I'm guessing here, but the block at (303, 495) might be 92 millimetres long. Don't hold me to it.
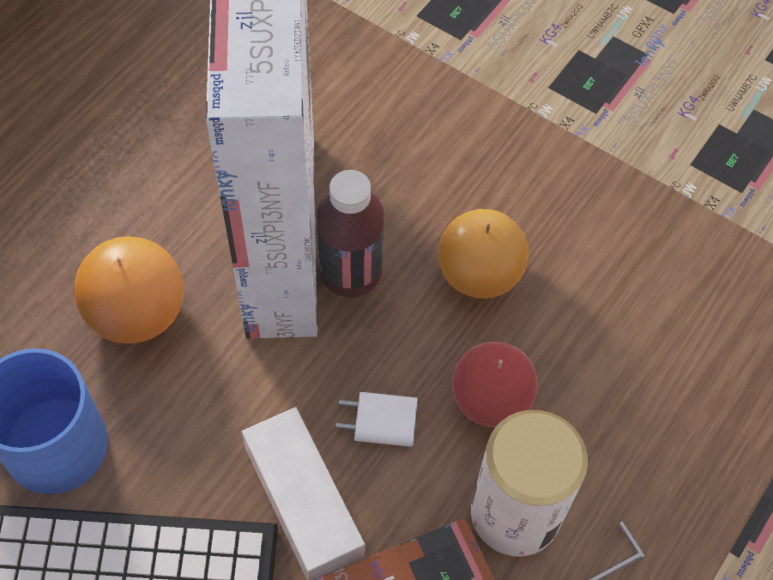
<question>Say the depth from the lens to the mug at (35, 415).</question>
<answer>895 millimetres.</answer>
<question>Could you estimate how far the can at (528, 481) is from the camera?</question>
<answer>748 millimetres.</answer>
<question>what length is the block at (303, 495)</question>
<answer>119 millimetres.</answer>
